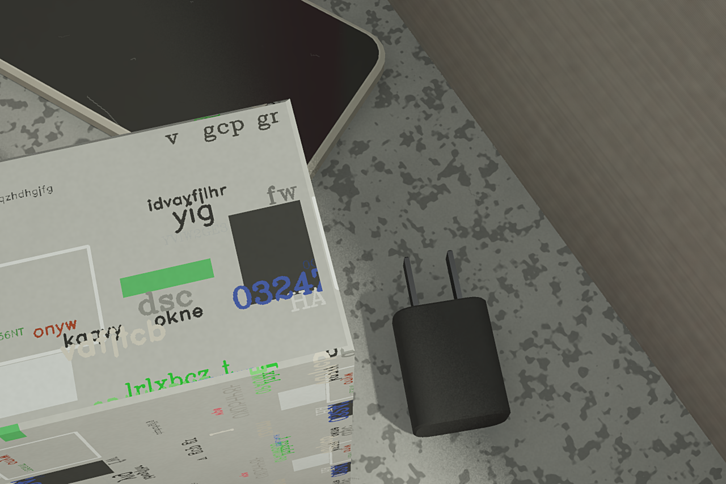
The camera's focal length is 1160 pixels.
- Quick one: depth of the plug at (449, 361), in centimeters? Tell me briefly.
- 31.6 cm, roughly.
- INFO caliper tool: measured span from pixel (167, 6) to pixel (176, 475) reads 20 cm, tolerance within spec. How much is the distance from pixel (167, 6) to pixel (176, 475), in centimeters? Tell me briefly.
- It comes to 20 cm.
